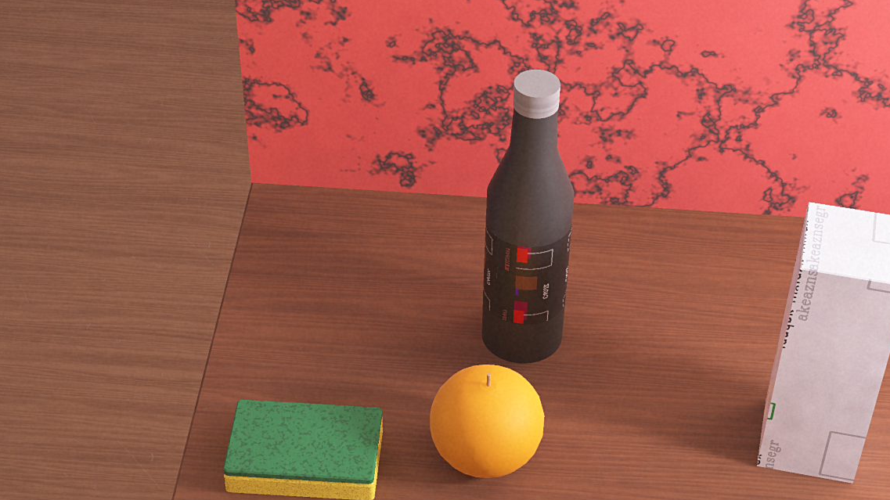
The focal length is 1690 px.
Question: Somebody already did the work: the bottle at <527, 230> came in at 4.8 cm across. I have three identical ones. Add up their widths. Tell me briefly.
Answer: Going by the figure you gave, it's 14.4 cm.

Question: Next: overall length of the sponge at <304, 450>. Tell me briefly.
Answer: The overall length of the sponge at <304, 450> works out to 8.5 cm.

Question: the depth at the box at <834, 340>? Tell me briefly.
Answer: Along the camera's viewing axis, the box at <834, 340> is 88.6 cm out.

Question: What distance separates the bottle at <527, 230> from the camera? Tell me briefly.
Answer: The bottle at <527, 230> sits 94.5 cm from the camera.

